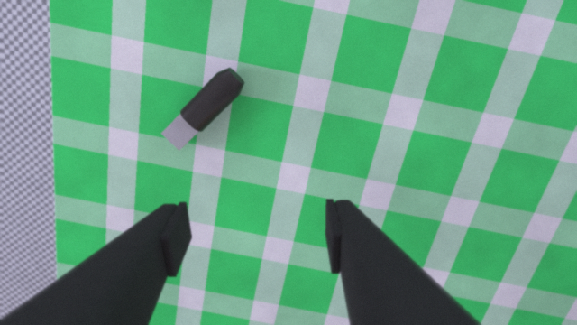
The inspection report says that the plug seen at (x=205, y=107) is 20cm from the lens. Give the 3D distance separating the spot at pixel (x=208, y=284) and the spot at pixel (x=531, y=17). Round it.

25cm.

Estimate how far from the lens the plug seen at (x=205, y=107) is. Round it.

20cm.

